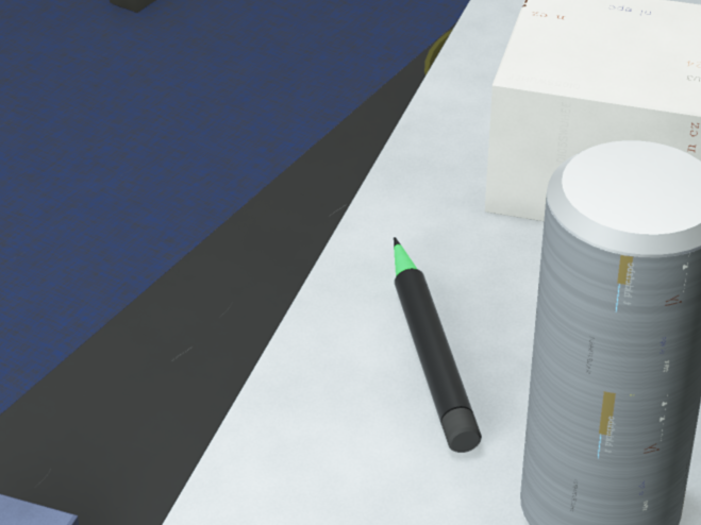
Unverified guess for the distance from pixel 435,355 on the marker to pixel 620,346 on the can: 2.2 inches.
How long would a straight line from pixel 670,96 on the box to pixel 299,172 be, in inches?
18.6
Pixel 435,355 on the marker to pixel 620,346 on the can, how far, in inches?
5.2
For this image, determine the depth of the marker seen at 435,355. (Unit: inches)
24.3
